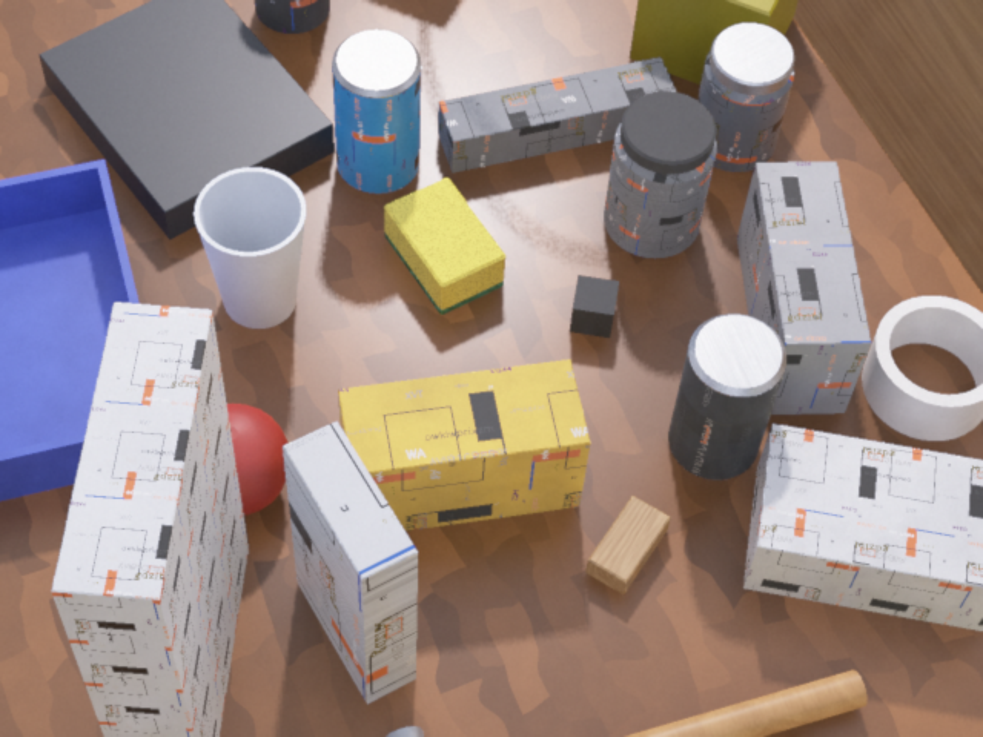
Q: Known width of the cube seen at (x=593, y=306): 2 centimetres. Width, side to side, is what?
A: 2 centimetres wide.
